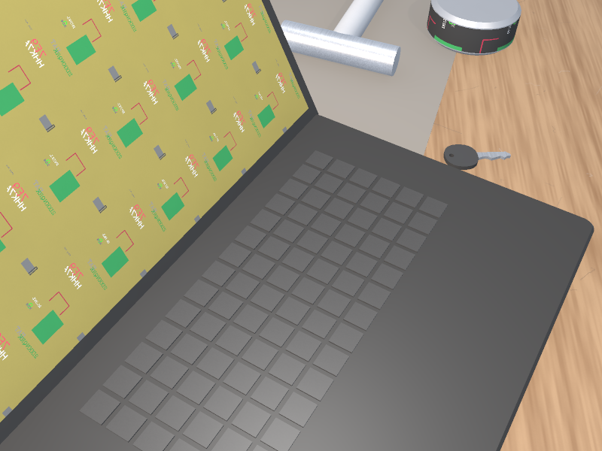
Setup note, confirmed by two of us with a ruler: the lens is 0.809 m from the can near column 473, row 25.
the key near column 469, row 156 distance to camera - 0.709 m
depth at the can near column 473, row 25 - 0.809 m
